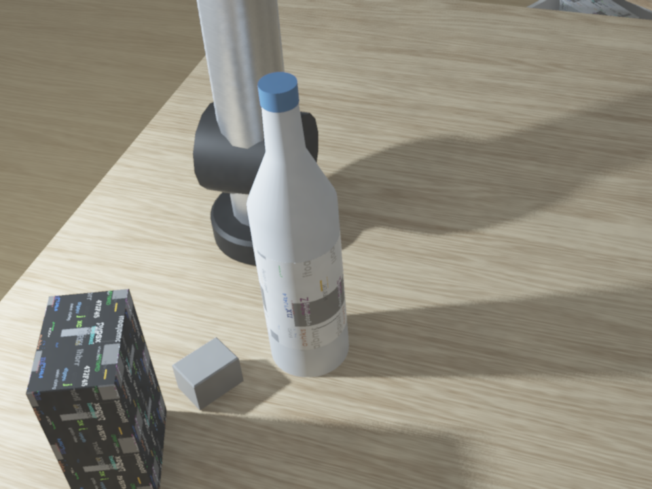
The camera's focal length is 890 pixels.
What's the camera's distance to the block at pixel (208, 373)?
0.809 m from the camera.

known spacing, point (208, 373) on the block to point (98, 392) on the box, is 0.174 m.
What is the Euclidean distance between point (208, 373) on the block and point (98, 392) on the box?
0.174 m, as you mentioned.

